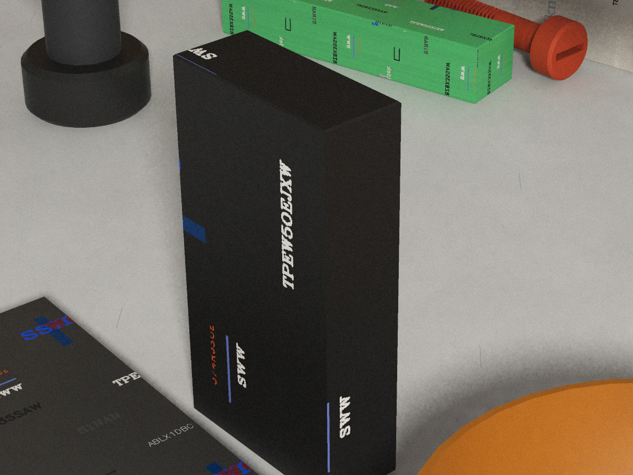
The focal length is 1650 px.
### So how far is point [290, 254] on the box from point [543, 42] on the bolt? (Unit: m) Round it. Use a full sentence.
As the crow flies, point [290, 254] on the box to point [543, 42] on the bolt is 0.43 metres.

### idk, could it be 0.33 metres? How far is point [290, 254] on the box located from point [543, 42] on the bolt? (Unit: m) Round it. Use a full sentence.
From point [290, 254] on the box to point [543, 42] on the bolt it is 0.43 metres.

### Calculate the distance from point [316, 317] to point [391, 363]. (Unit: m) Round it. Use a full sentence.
The segment joining point [316, 317] and point [391, 363] has a length of 0.05 metres.

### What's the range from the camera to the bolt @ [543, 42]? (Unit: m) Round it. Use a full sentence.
The depth of the bolt @ [543, 42] is 1.01 metres.

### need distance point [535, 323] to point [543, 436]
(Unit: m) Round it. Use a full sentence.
Taking depth into account, point [535, 323] and point [543, 436] are 0.17 metres apart.

